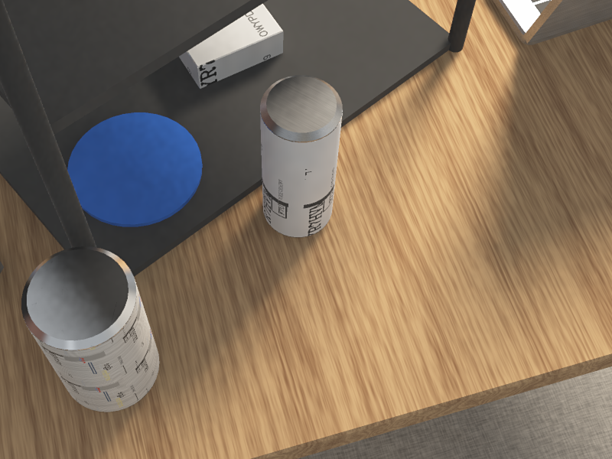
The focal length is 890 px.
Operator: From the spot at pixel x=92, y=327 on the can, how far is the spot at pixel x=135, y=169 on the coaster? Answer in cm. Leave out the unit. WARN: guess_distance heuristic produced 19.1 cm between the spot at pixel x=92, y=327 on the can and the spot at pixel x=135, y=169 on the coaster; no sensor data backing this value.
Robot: 20.8
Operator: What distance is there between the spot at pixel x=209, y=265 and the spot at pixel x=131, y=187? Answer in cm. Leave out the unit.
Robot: 8.6
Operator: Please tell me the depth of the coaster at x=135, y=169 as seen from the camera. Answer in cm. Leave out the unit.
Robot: 68.2
